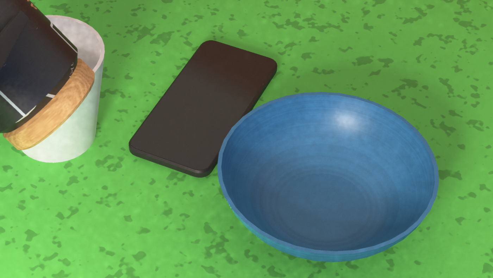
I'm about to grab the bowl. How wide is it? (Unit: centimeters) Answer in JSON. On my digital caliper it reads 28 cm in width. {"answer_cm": 28}
